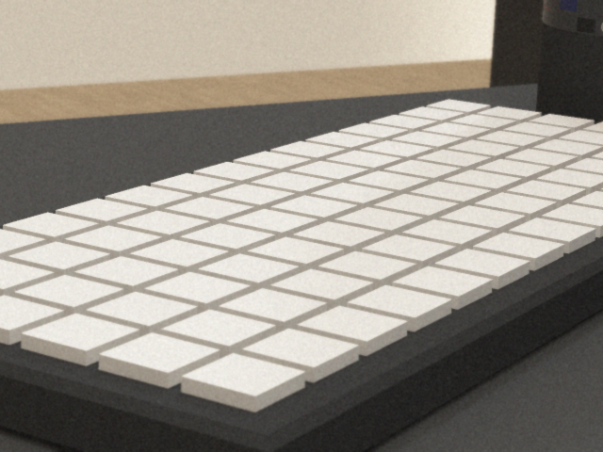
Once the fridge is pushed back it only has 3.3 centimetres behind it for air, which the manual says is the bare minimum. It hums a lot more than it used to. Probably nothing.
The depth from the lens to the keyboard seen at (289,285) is 35.4 centimetres.
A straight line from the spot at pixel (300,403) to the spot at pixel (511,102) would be 39.5 centimetres long.
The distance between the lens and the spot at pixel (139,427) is 29.2 centimetres.
